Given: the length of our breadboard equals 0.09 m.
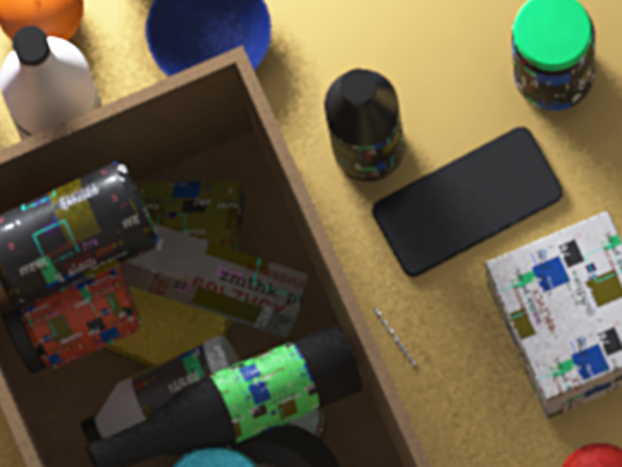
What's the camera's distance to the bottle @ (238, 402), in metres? 4.15 m
